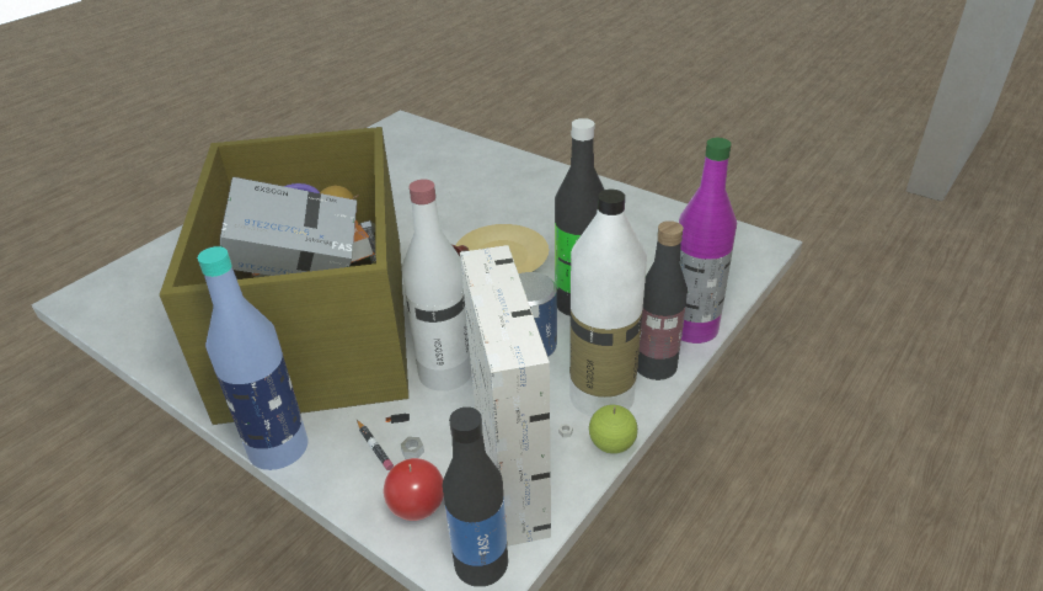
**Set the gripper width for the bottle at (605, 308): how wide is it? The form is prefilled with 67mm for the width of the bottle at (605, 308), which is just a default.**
84mm

